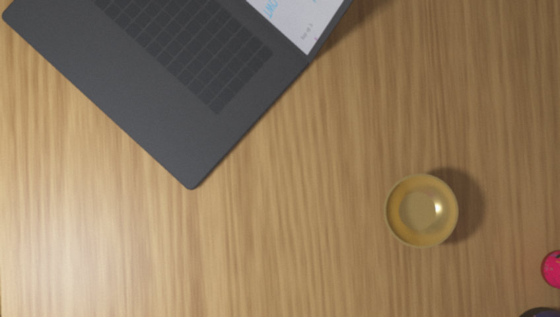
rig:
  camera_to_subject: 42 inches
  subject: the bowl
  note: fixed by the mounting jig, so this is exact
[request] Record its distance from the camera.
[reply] 42 inches
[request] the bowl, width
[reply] ~3.8 inches
